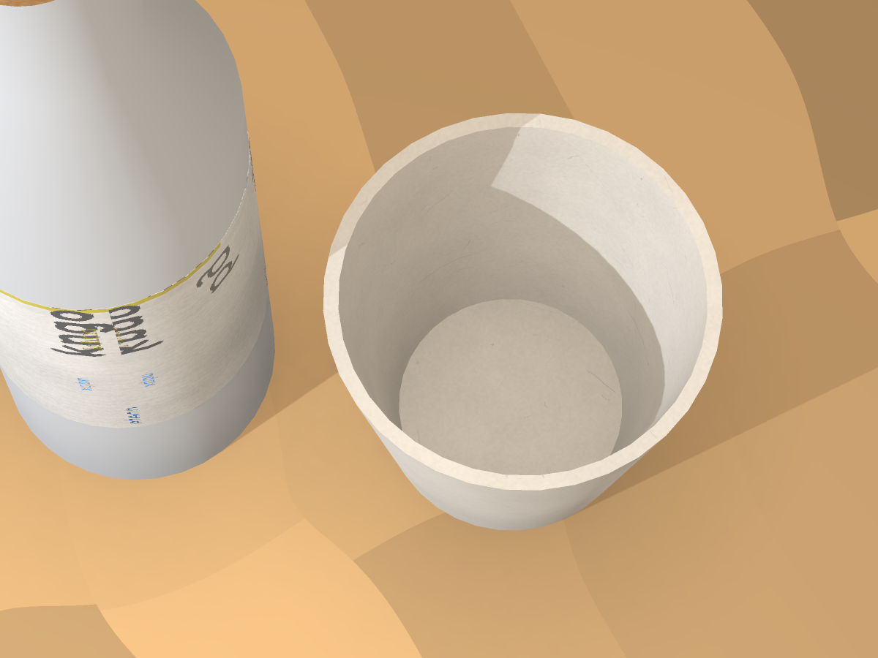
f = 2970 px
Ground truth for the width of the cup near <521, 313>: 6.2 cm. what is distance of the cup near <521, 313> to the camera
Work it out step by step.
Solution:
True size ≈ 6.2 cm (given)
Edges: (376, 433), (666, 173)
Size in the image = sqrt((666 - 376)^2 + (433 - 173)^2) = 389 px
Depth = focal length * true size / size in the image = 2970 * 6.2 / 389 = 47.3 cm
